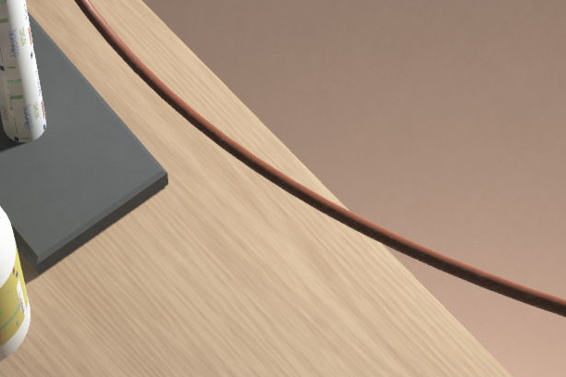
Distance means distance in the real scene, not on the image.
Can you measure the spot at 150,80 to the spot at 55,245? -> 0.195 m
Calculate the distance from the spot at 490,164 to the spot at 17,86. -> 0.807 m
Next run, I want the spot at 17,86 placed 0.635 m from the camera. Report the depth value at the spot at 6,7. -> 0.834 m
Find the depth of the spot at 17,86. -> 0.89 m
